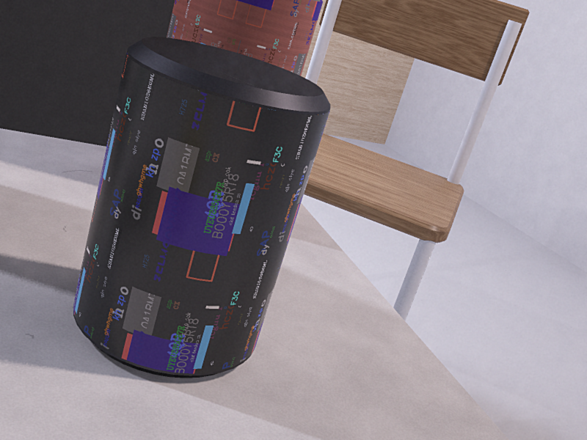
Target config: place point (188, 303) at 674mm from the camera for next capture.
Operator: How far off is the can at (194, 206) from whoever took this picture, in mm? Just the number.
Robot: 229
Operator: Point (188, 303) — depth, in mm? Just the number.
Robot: 242
